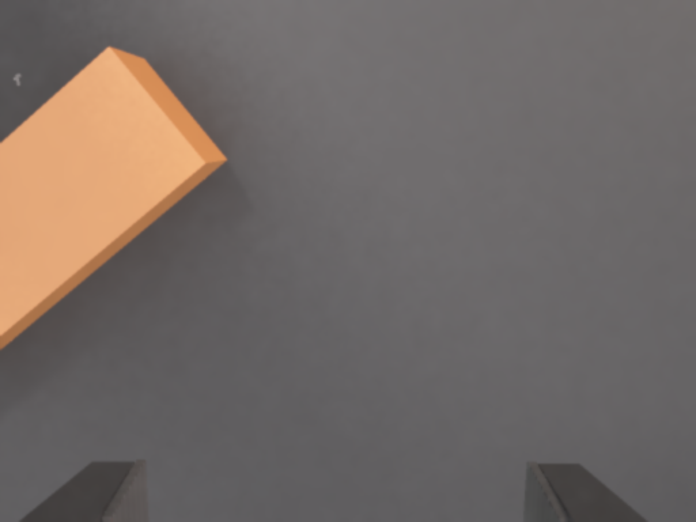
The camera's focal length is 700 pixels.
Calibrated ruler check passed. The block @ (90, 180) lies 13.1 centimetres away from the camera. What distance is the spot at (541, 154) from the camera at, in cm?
~14.7 centimetres
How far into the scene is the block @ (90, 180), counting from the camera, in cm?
13.1 centimetres
